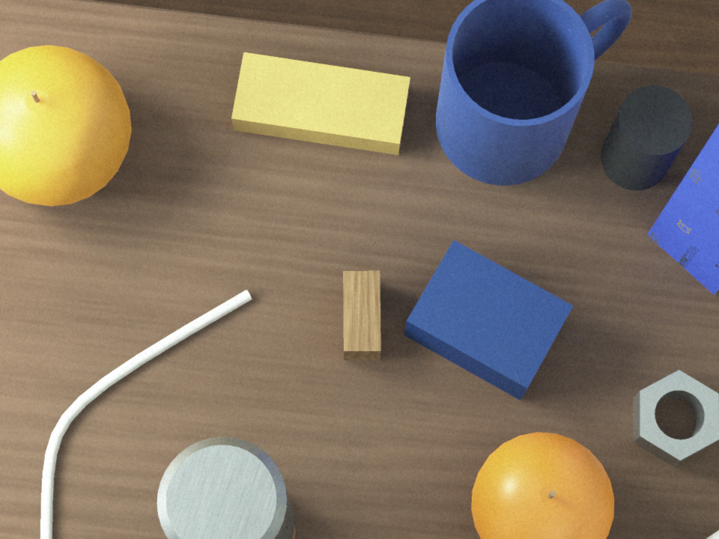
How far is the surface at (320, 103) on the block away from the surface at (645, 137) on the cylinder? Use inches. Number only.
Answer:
6.5
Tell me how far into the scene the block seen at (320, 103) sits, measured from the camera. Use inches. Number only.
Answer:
33.1
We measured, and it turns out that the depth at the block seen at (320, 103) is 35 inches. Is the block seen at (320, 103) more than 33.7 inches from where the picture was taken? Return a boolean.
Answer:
True
